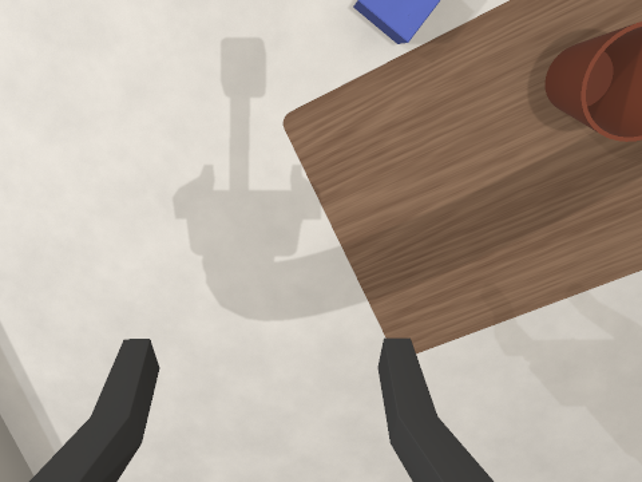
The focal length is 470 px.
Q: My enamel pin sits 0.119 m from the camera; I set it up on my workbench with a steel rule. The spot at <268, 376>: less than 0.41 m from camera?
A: no
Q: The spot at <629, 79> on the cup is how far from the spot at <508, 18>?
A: 0.104 m
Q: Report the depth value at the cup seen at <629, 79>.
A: 0.388 m
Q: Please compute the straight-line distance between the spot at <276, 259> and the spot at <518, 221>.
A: 0.229 m
